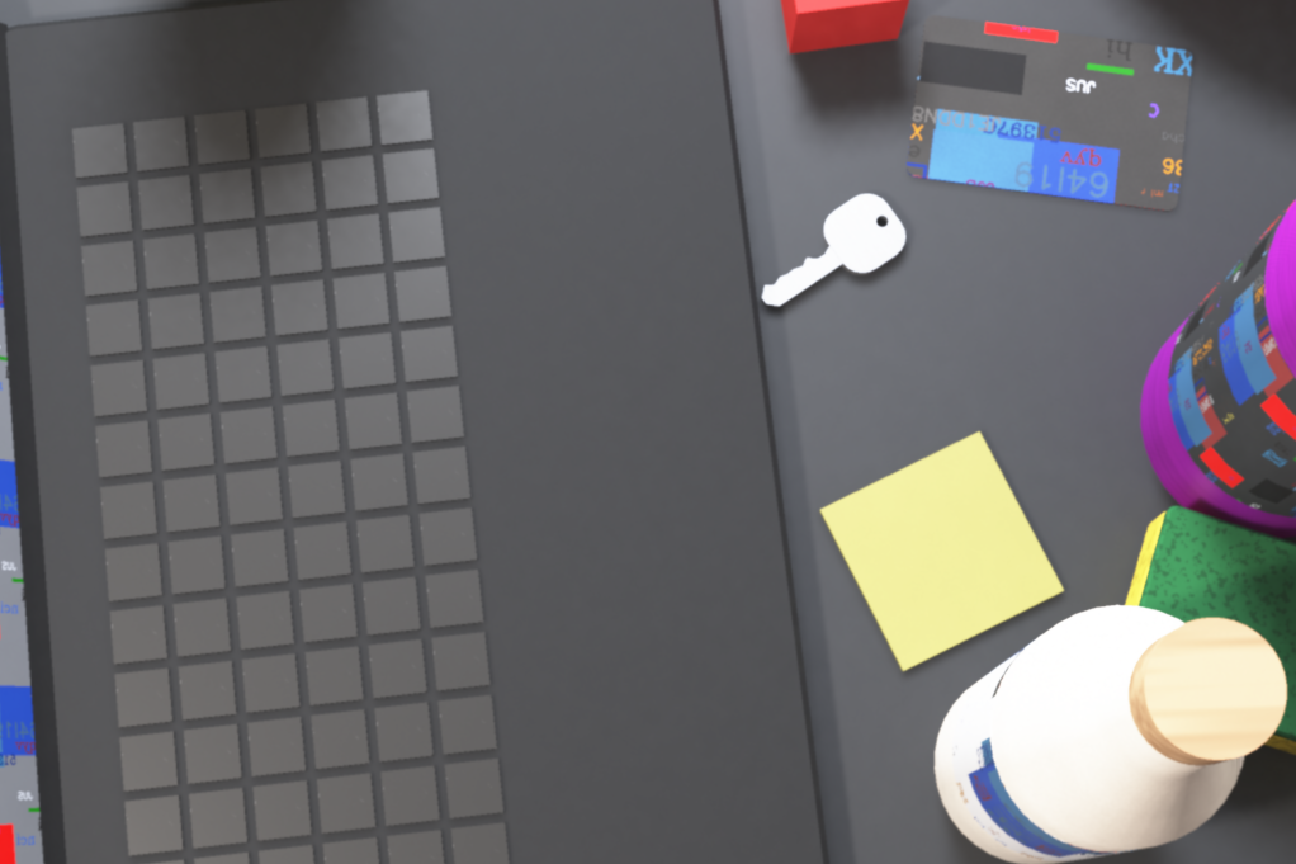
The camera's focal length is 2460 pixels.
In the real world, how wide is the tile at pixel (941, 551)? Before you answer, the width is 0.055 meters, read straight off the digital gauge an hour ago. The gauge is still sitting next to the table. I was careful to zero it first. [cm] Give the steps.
Physical size ~ 5.5 cm, as given
Answer: 5.5 cm
